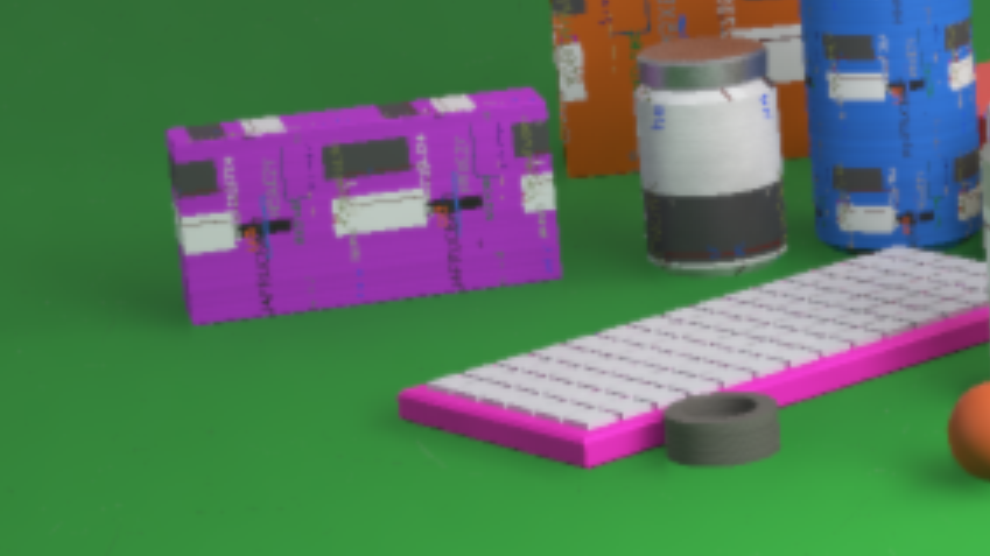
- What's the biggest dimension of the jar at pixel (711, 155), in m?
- I'd put the jar at pixel (711, 155) at 0.11m.
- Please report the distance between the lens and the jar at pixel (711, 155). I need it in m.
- About 2.08m from the camera.
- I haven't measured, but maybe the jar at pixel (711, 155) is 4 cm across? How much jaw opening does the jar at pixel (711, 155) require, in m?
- Close to 0.07m.
